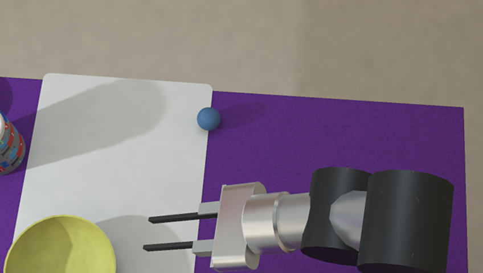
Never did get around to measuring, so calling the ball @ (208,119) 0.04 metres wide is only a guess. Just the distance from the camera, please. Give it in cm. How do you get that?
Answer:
Physical size ≈ 3.8 cm
Edges: (197, 118), (220, 118)
Apparent size = 220 - 197 = 23 px
Focal length ≈ 760 px
Depth = focal length * physical size / apparent size = 760 * 3.8 / 23 = 125.6 cm
